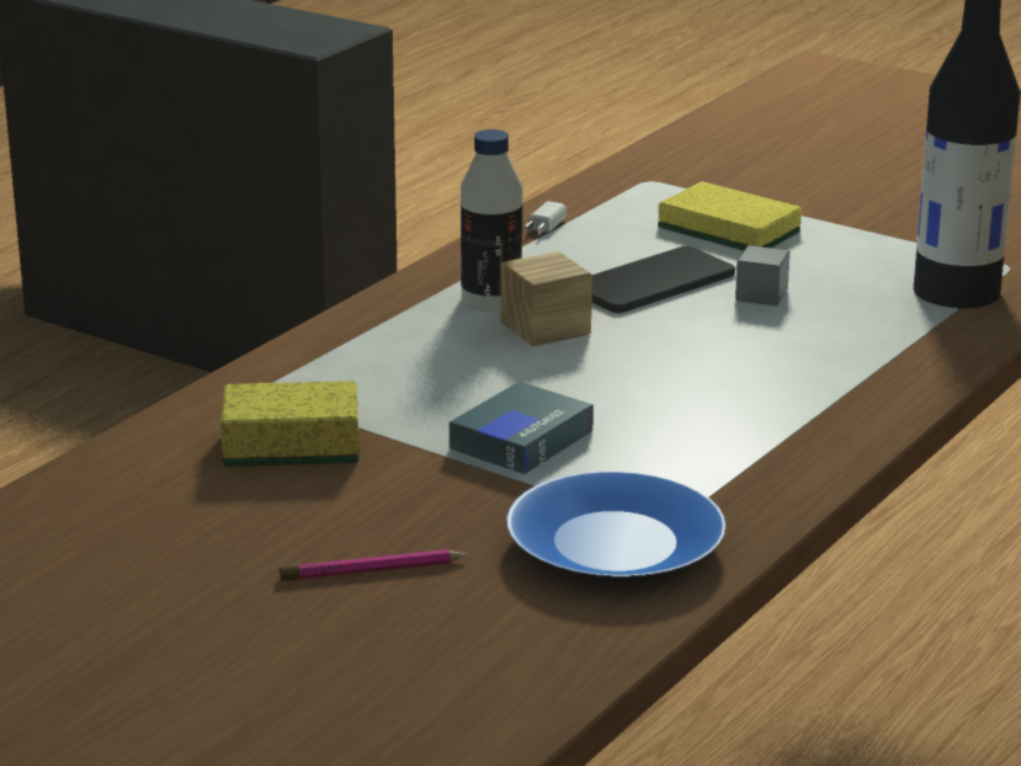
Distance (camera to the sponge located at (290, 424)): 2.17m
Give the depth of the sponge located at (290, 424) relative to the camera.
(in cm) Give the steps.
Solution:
Distance from the camera = 217.0 cm (your figure)
Answer: 217.0 cm
